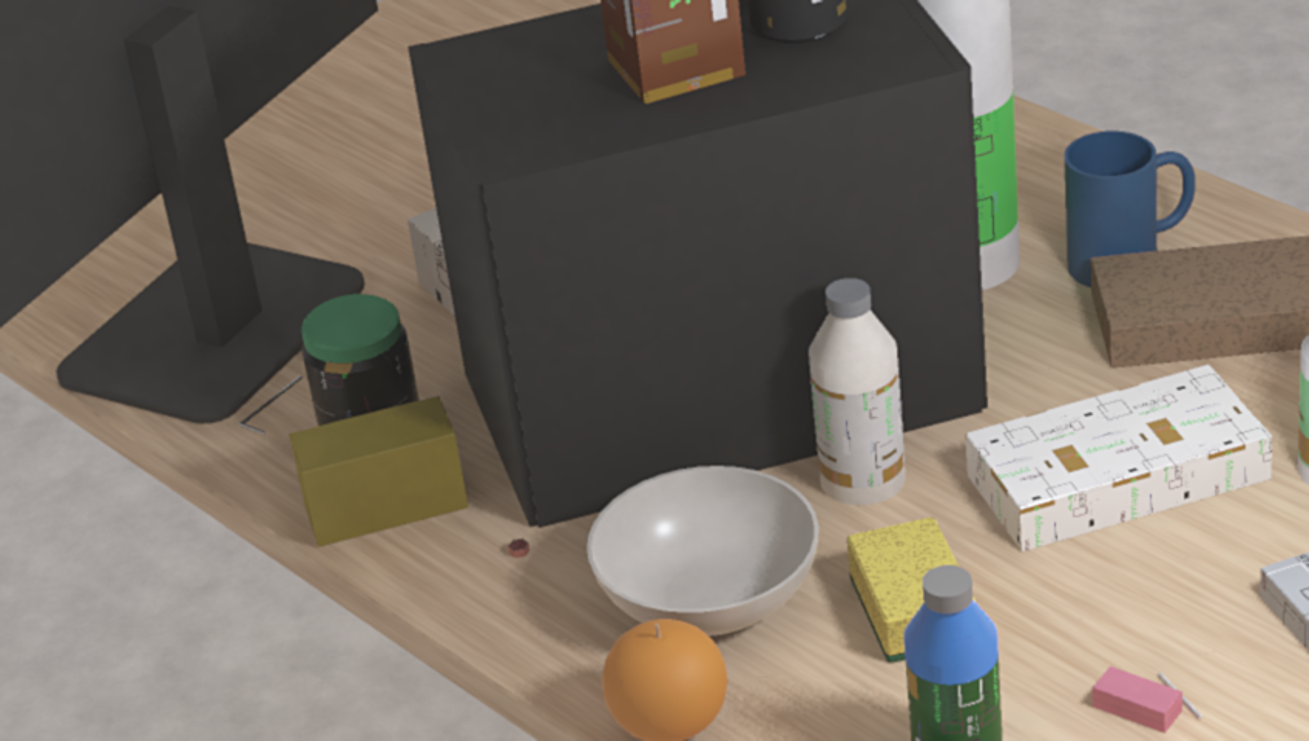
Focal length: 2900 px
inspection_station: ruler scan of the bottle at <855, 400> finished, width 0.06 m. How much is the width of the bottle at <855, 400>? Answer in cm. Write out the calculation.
Actual span = 6.0 cm, as given
No estimate is needed, so the answer is 6.0 cm.
